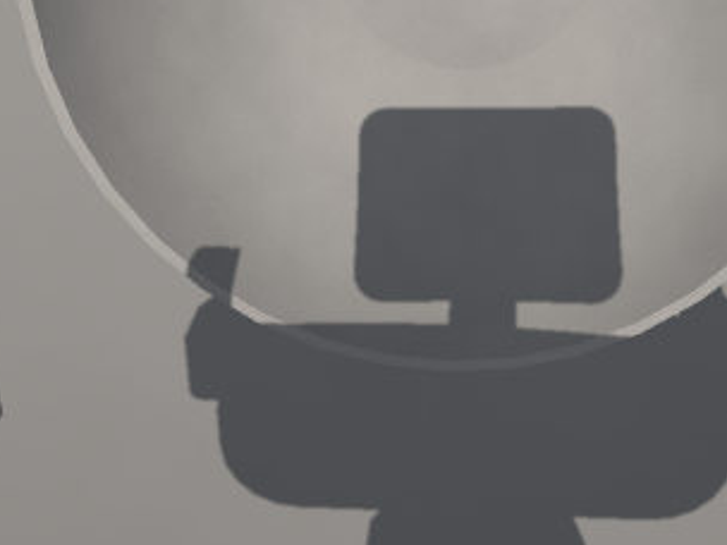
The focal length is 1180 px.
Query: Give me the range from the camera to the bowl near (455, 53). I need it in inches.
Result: 12.4
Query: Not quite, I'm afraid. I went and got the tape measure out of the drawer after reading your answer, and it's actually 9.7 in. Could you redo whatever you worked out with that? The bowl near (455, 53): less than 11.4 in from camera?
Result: Yes
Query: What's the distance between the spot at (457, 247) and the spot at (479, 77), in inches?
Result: 1.5
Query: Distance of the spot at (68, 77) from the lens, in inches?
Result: 8.2
